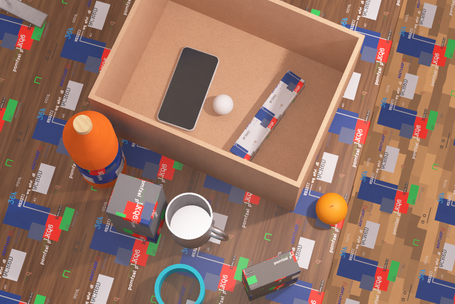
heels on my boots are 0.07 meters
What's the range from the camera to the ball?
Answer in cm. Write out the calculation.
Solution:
Actual size: about 3.8 cm
Opposite edges: (212, 104), (233, 104)
Size in pixels = 233 - 212 = 21 px
Focal length: about 1150 px
Distance from the camera = focal length * actual size / size in pixels = 1150 * 3.8 / 21 = 208.1 cm
